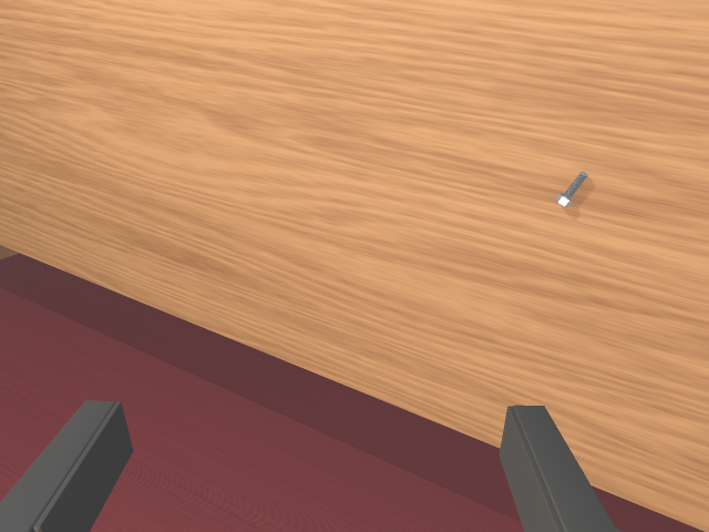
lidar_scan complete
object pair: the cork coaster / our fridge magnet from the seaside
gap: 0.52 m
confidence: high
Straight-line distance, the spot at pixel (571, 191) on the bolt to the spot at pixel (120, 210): 0.472 m.
